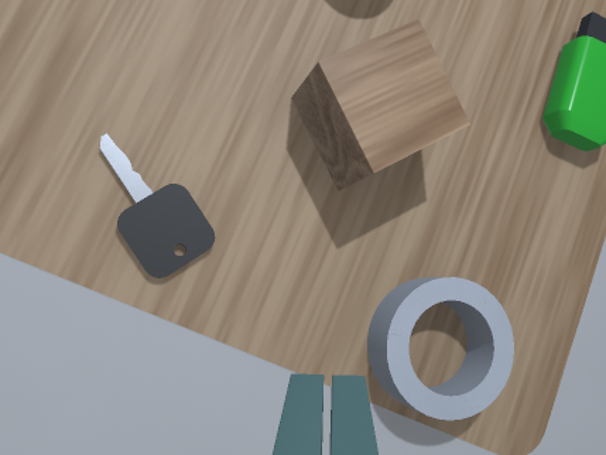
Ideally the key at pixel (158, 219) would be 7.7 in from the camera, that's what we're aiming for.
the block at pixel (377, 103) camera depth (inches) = 7.4
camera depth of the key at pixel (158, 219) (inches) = 8
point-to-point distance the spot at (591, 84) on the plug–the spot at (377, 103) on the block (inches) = 4
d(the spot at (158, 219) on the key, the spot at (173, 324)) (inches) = 1.4
